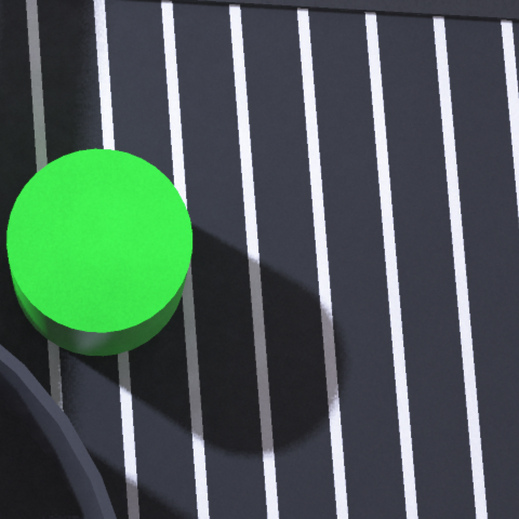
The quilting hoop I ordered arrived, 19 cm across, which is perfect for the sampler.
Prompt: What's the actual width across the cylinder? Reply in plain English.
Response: It measures about 5.1 cm.

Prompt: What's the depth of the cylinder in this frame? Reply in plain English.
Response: Somewhere near 76.5 cm.

